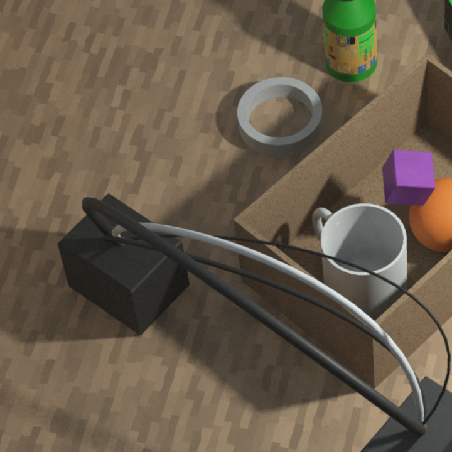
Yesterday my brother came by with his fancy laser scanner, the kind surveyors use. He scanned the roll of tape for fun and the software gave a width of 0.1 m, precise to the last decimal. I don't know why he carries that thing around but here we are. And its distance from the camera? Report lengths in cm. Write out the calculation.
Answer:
True size = 10.0 cm, as given
Edge pixels: (238, 117), (322, 117)
Size in the image = 322 − 238 = 84 px
Focal length ≈ 2080 px
Distance from the camera = focal length × true size ÷ size in the image = 2080 × 10.0 ÷ 84 = 247.6 cm
